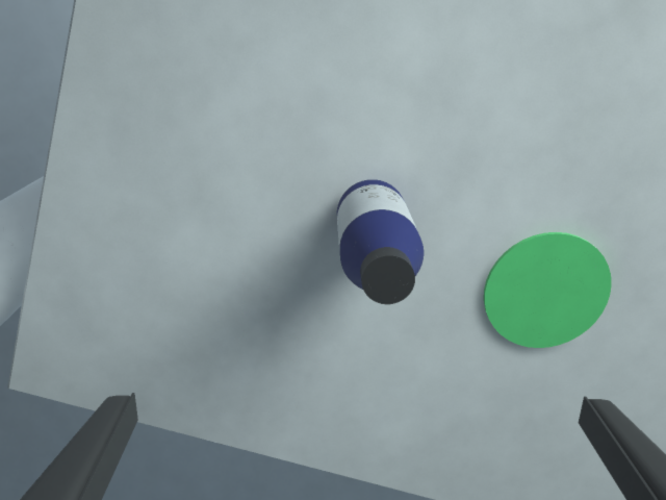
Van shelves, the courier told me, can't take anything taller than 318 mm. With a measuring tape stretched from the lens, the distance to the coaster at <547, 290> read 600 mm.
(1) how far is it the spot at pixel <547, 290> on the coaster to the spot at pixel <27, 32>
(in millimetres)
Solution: 1502
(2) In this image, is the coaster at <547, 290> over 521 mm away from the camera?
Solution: yes
